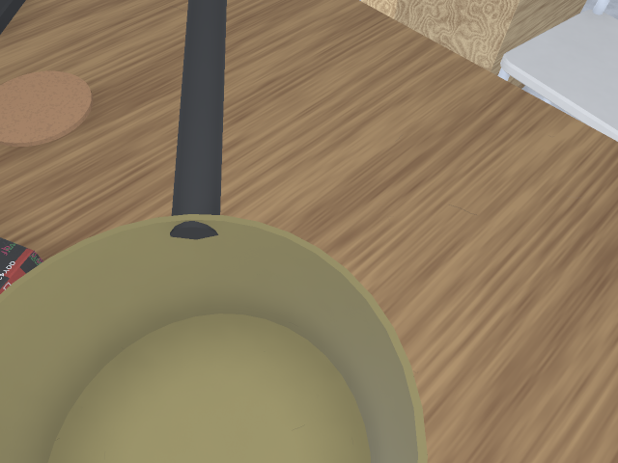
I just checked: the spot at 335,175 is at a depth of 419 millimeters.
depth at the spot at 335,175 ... 419 millimeters.
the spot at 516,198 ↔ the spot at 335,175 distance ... 163 millimeters.
